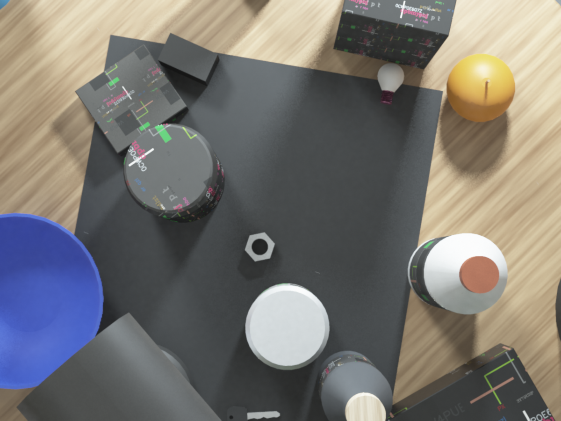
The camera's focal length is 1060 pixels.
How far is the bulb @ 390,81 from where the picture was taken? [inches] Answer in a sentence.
Seen from the camera, the bulb @ 390,81 lies at a depth of 40.6 inches.
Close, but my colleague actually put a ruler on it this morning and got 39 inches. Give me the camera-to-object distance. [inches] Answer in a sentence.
The distance between the lens and the bulb @ 390,81 is 39 inches.
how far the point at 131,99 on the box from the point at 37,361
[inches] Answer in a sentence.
As the crow flies, the point at 131,99 on the box to the point at 37,361 is 10.1 inches.
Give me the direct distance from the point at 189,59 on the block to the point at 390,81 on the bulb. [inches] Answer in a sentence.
The direct distance between the point at 189,59 on the block and the point at 390,81 on the bulb works out to 7.4 inches.
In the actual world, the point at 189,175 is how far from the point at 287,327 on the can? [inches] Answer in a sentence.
From the point at 287,327 on the can to the point at 189,175 it is 6 inches.
